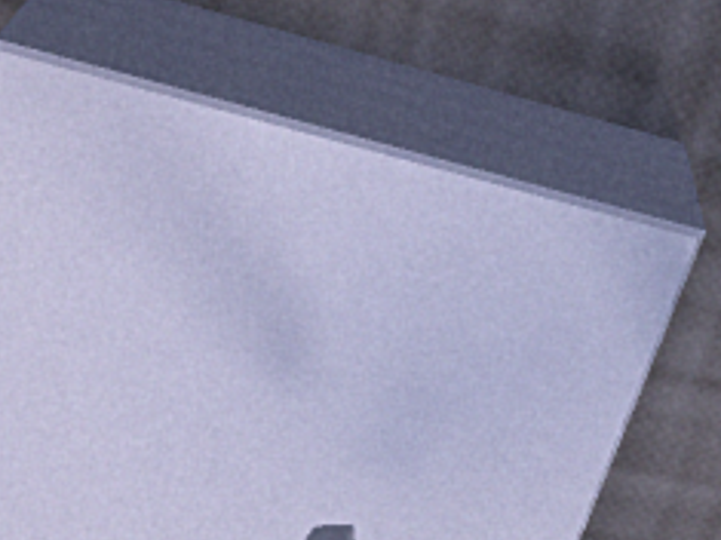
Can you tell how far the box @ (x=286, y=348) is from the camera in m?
0.17 metres

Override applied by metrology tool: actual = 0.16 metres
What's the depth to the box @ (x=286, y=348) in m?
0.16 metres

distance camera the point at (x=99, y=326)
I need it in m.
0.16 metres

